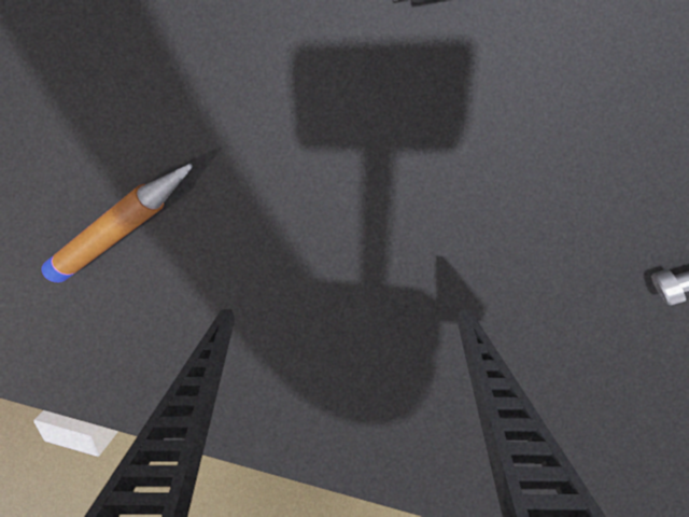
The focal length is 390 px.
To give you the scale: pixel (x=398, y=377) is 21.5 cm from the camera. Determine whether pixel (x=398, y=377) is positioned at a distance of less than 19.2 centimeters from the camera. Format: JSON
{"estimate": false}
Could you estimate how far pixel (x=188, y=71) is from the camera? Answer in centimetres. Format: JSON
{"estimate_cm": 15.1}
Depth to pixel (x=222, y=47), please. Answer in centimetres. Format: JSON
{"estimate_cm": 14.4}
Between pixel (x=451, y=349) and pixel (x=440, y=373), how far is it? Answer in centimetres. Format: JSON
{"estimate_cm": 1.8}
